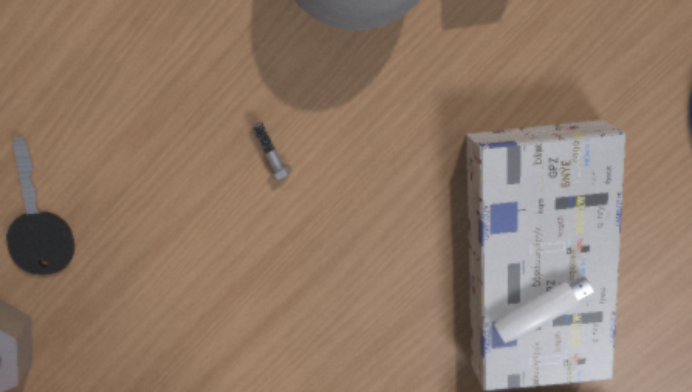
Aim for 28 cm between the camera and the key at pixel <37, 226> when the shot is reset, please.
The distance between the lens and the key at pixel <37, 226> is 30 cm.
